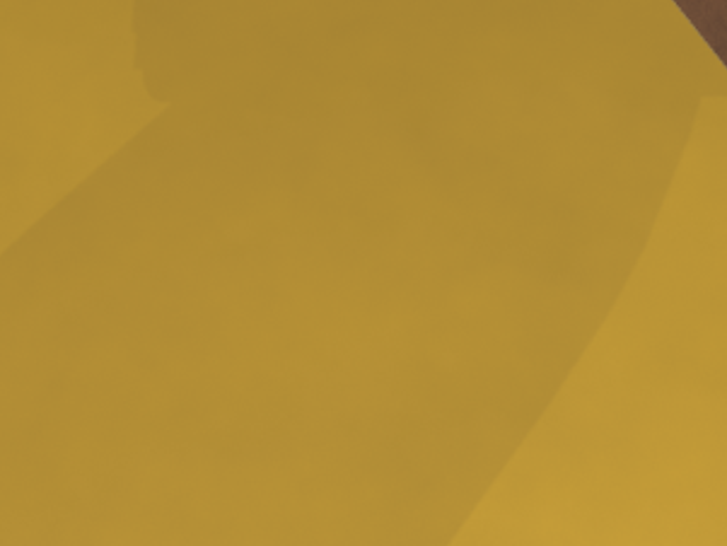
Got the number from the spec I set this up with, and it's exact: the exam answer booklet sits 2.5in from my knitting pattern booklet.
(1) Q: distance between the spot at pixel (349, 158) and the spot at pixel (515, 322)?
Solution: 3.3in.
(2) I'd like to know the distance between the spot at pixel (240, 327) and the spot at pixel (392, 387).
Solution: 2.1in.
